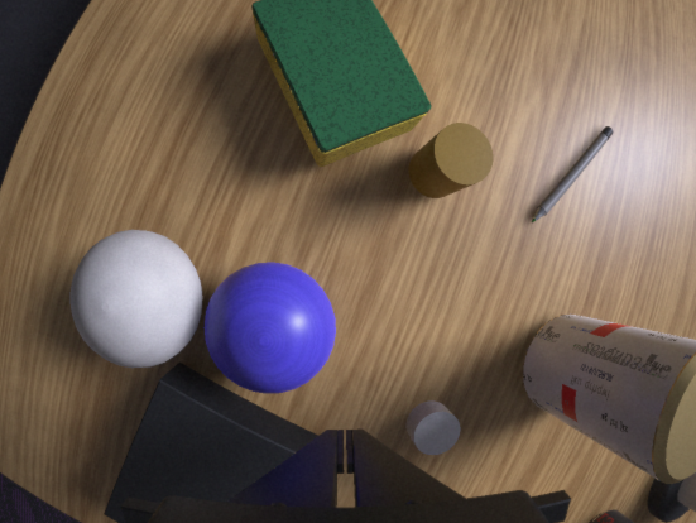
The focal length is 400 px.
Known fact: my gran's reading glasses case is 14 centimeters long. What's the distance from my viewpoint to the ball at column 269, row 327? about 15.3 centimeters
